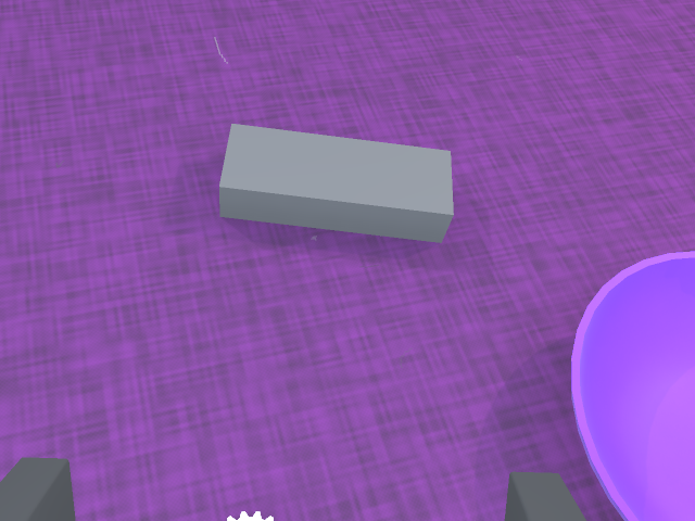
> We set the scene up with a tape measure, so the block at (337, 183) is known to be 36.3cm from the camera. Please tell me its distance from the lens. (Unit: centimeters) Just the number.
36.3
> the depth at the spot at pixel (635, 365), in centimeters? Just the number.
34.9
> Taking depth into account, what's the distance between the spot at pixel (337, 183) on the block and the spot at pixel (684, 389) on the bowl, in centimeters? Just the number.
20.3
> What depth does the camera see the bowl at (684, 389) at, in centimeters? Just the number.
34.8
